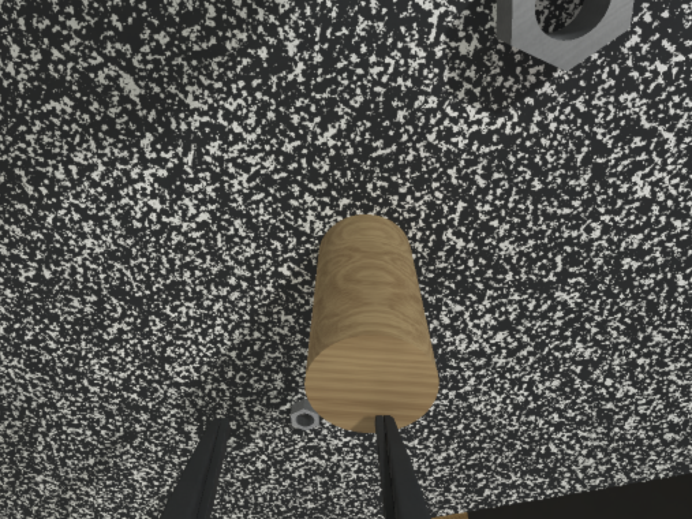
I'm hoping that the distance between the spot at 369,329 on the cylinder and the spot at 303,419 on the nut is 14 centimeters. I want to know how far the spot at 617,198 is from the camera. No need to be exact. 18 centimeters.
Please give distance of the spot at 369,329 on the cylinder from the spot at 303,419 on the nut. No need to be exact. 13 centimeters.
